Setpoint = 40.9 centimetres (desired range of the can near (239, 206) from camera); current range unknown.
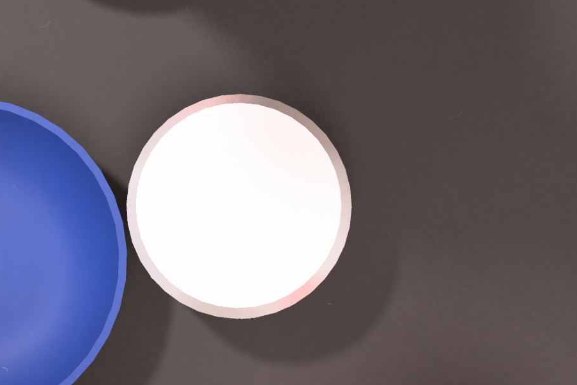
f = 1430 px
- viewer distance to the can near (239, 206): 53.7 centimetres
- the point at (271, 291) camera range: 53.4 centimetres
